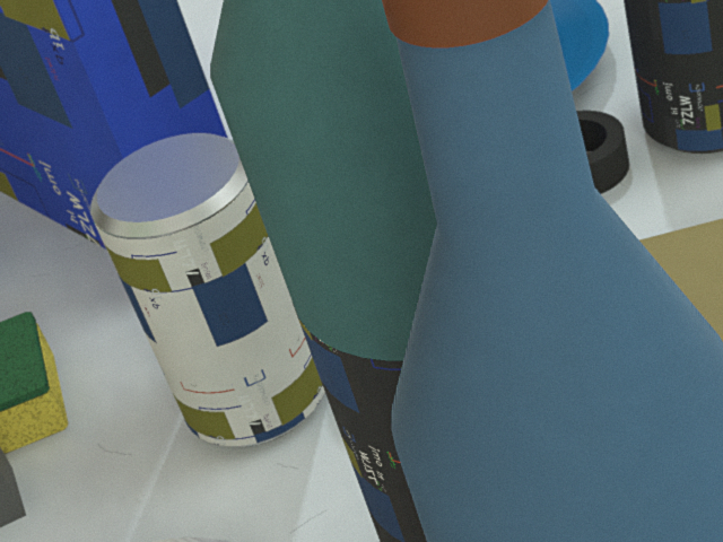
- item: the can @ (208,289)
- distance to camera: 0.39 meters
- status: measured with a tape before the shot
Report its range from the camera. 0.39 meters.
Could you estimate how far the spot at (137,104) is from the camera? 0.465 meters.
